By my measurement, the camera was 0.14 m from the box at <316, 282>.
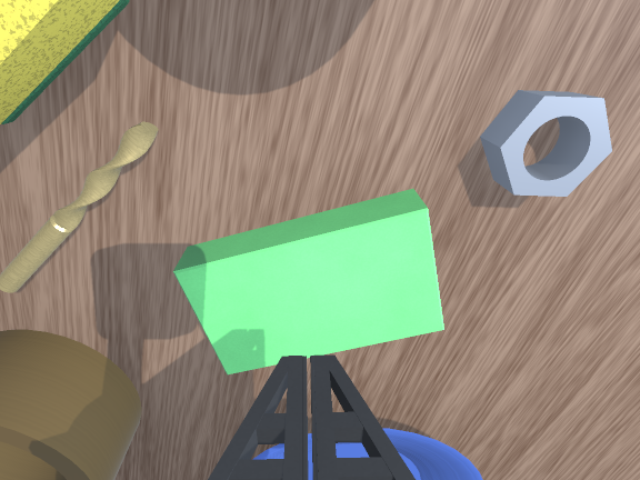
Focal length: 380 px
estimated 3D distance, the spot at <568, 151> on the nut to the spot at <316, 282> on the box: 0.098 m
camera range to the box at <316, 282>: 0.14 m
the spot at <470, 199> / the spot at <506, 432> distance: 0.147 m
